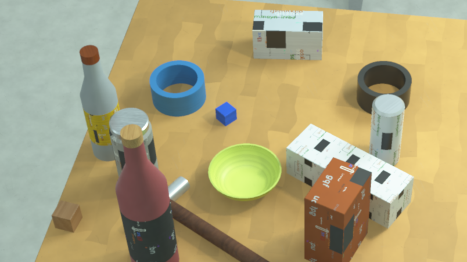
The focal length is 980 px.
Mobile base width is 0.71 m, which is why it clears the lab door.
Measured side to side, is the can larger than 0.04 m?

Yes

